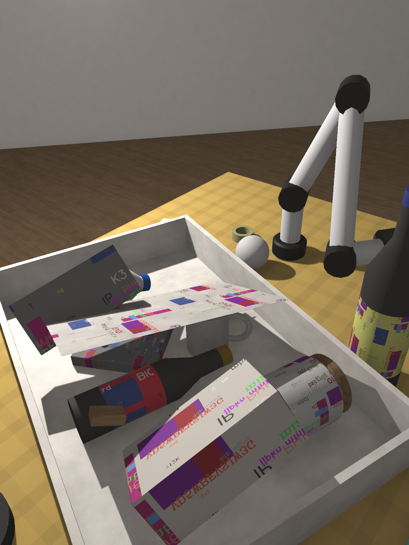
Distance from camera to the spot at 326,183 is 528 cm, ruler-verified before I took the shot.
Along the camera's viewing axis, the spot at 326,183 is 528 cm out.
